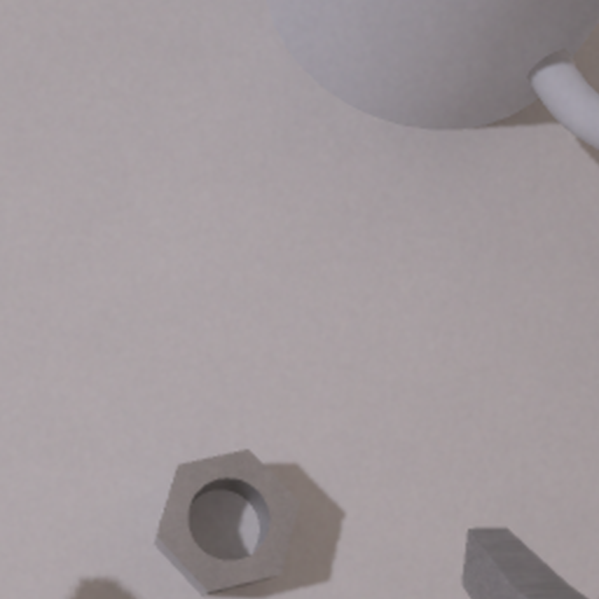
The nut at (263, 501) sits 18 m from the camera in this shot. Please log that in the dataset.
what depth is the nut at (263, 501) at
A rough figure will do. It looks closer to 18 centimeters, so I'd double-check that 18 m.
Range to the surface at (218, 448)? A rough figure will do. 19 centimeters
